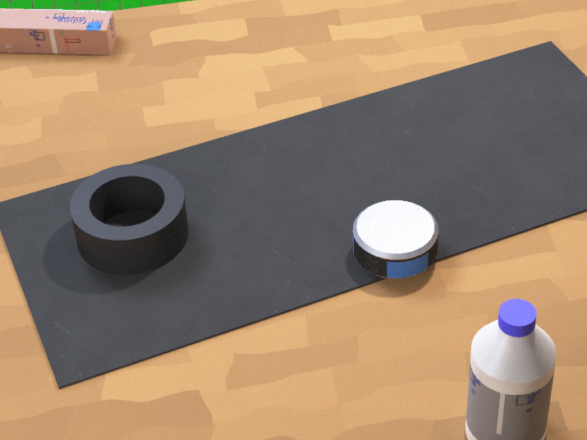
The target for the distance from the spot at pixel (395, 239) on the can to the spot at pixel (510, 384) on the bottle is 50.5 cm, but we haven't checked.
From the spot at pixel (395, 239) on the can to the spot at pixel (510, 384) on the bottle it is 26 cm.
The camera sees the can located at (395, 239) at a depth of 127 cm.
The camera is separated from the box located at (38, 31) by 156.8 cm.
